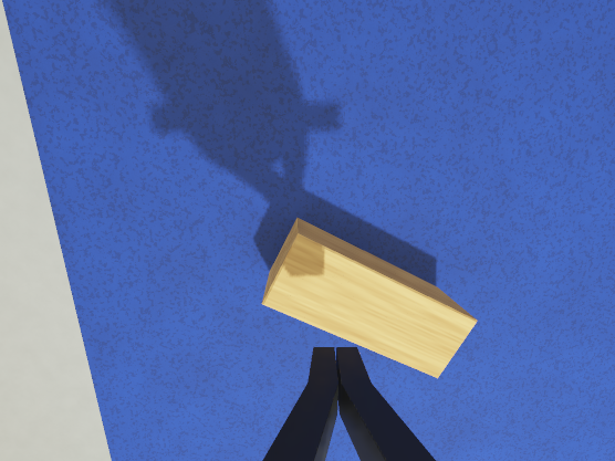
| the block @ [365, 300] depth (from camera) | 16.9 centimeters. |
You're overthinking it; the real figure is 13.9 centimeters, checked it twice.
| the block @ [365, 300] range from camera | 13.9 centimeters. |
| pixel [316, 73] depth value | 15.8 centimeters. |
